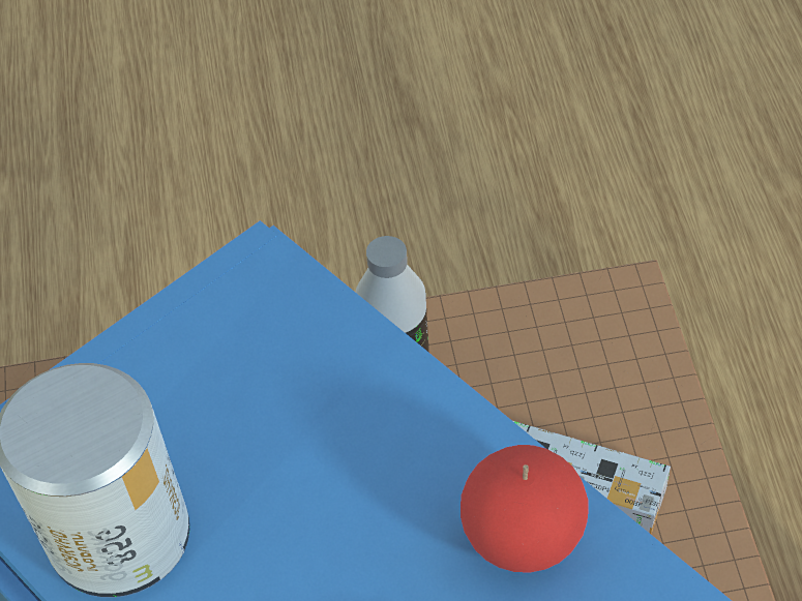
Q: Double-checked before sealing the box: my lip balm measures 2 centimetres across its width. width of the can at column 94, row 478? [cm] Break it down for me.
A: Distance from the camera ≈ 69.3 cm
Edges: (26, 515), (165, 445)
Span in the image = √((165 - 26)² + (515 - 445)²) = 156 px
Focal length ≈ 1480 px
Real span = distance from the camera × span in the image / focal length = 69.3 × 156 / 1480 = 7.3 cm
